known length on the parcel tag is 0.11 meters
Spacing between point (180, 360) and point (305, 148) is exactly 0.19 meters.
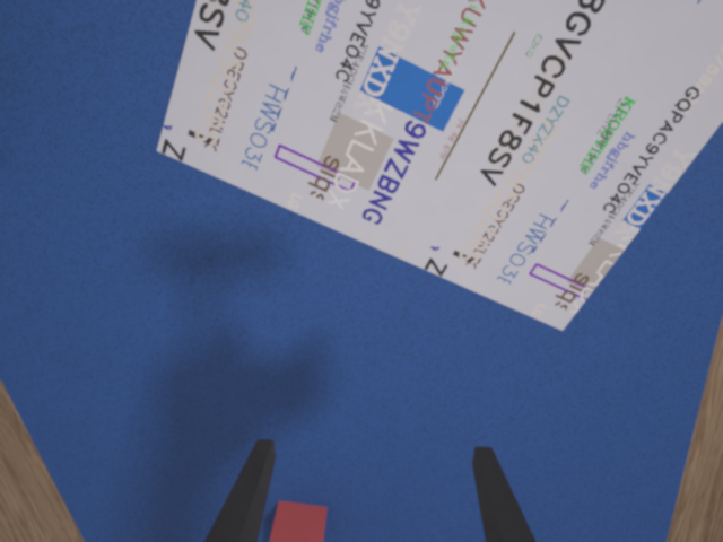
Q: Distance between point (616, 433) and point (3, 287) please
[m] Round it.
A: 0.47
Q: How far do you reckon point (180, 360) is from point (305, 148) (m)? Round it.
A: 0.19
